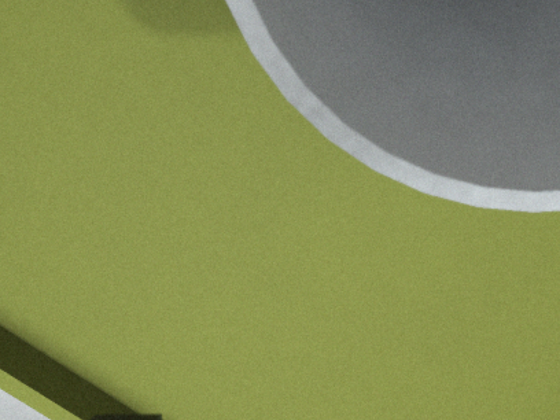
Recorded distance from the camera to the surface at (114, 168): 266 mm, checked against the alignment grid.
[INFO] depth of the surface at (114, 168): 266 mm
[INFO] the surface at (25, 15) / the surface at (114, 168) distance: 54 mm
